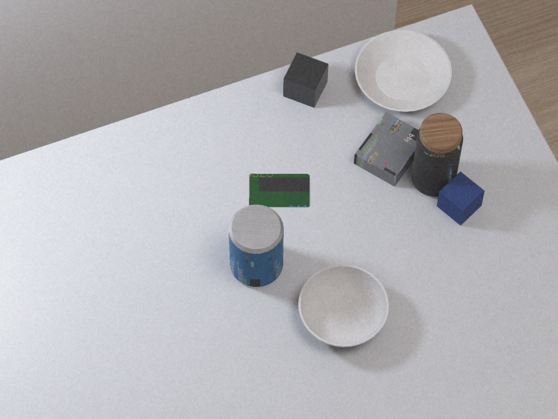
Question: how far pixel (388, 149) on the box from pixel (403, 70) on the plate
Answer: About 0.5 feet

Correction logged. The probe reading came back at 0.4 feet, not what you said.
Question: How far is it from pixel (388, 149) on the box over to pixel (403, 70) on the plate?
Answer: 0.4 feet

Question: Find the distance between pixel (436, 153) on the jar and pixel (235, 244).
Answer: About 0.8 feet

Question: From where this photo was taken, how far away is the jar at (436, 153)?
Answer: About 6.5 feet

